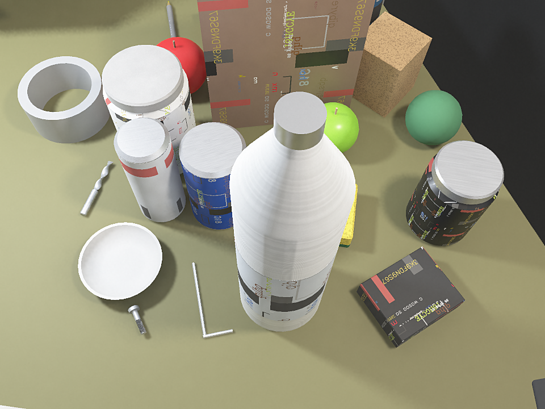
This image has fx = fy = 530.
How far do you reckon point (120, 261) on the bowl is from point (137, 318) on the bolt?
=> 0.071m.
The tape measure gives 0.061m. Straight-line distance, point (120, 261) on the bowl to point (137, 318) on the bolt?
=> 0.061m.
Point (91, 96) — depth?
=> 0.542m.
